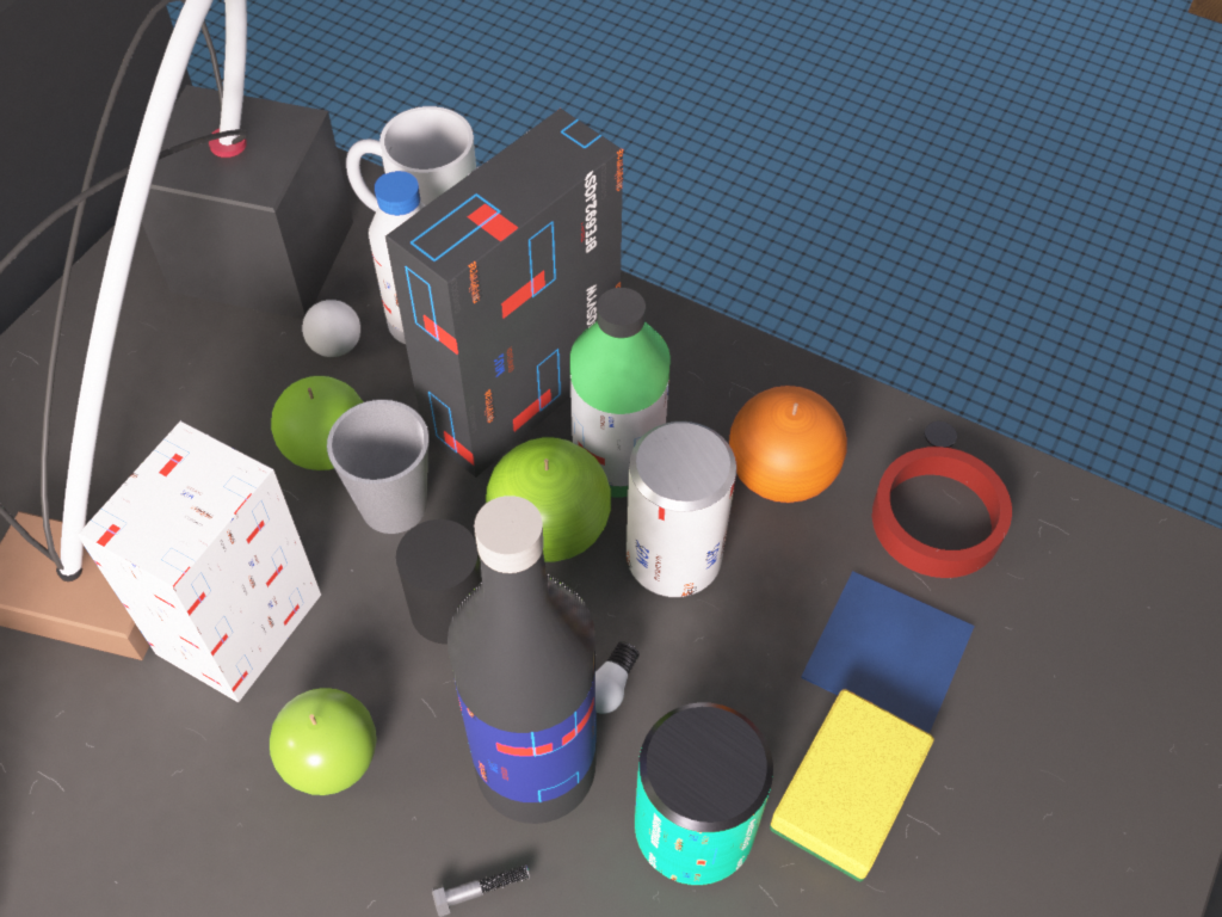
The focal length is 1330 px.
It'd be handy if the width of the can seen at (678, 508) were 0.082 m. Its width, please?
Maybe 0.064 m.

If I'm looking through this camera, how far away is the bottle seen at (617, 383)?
Looks like 0.845 m.

